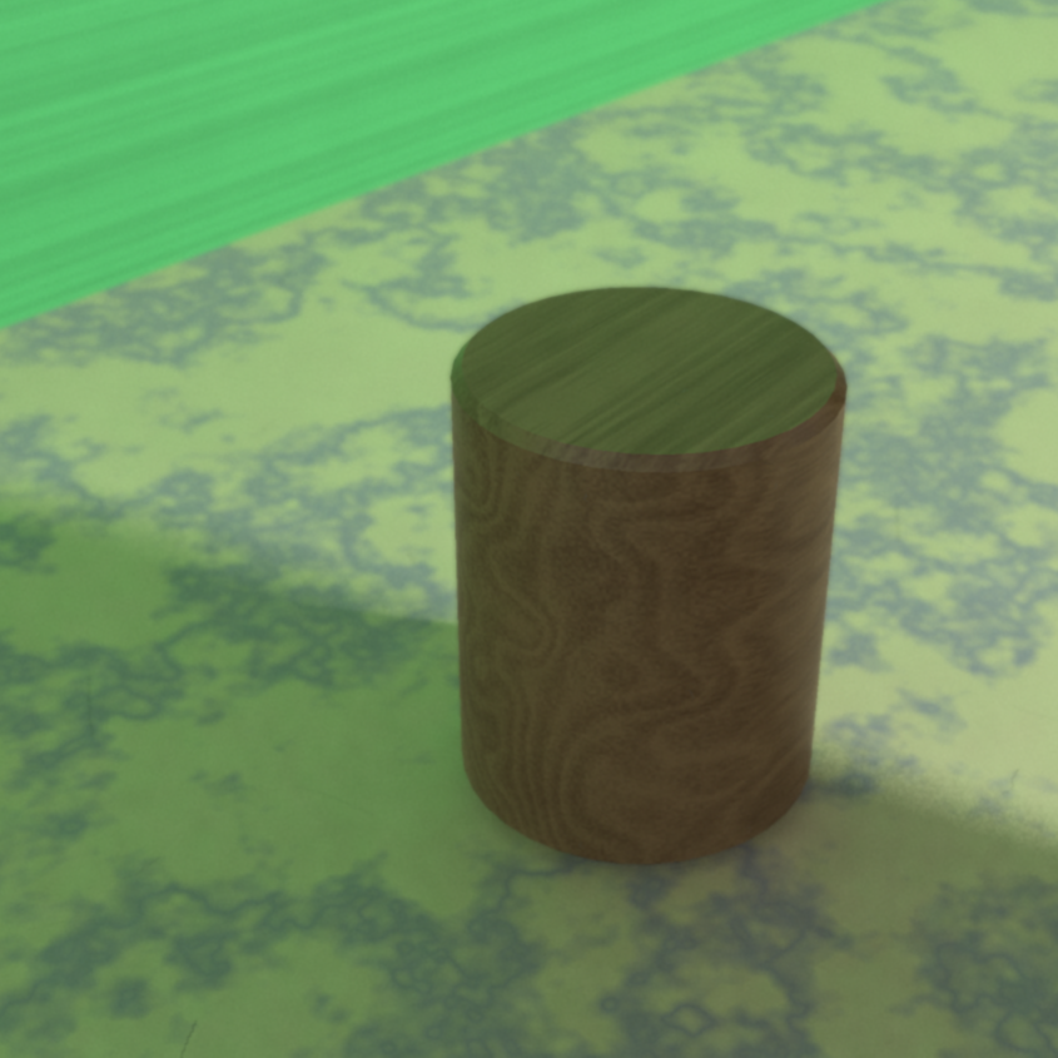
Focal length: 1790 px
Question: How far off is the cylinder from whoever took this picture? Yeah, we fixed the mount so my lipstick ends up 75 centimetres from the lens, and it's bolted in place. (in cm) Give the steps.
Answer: Real span ≈ 4.6 cm
Opposite edges: (456, 575), (828, 575)
Apparent span = 828 - 456 = 372 px
Distance = focal length * real span / apparent span = 1790 * 4.6 / 372 = 22.1 cm
